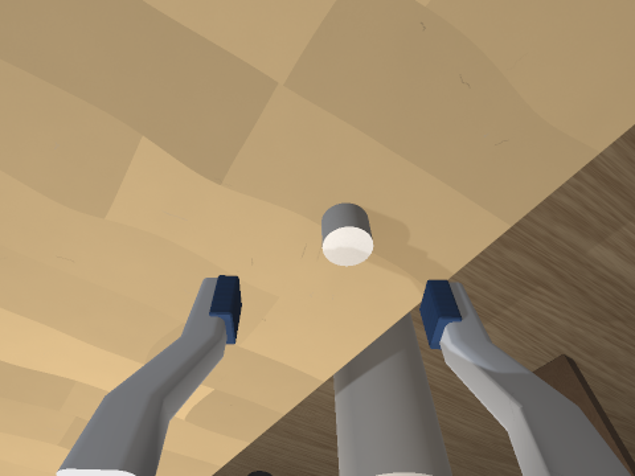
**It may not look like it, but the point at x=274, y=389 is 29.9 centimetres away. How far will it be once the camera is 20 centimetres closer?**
9.9 centimetres

